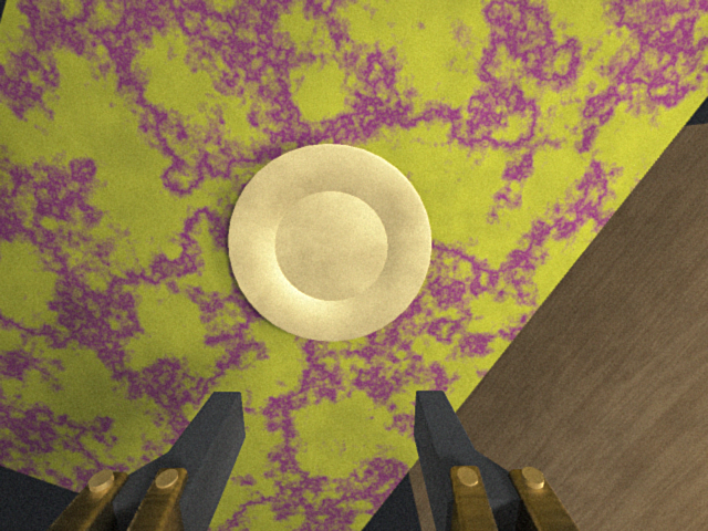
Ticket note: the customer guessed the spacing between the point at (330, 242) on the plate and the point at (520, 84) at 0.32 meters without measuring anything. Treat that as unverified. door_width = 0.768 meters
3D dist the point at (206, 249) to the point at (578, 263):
0.74 meters
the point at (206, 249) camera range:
0.374 meters
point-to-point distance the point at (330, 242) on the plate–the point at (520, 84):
0.256 meters
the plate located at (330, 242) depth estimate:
0.374 meters
